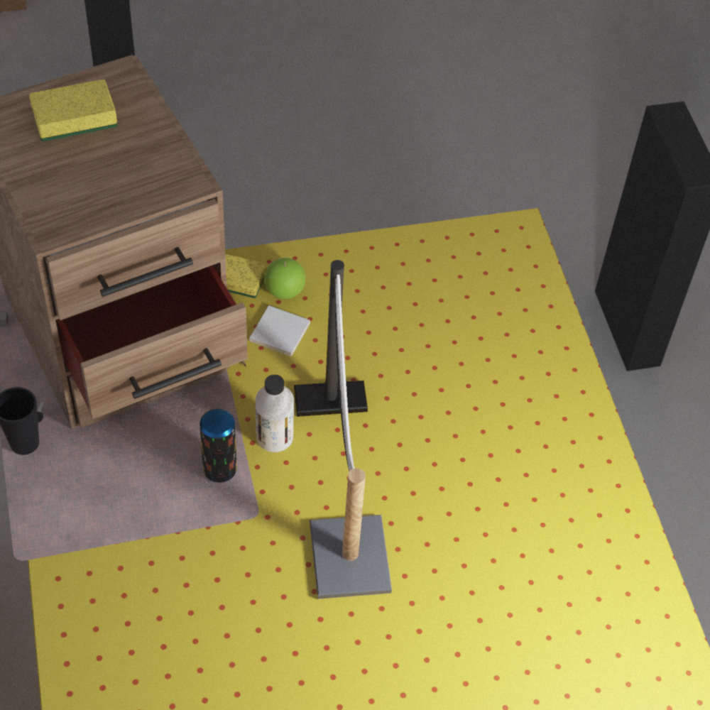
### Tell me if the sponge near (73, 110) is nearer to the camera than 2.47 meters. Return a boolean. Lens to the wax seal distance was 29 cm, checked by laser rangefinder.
True

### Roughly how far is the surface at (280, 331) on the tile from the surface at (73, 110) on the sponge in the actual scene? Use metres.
0.54

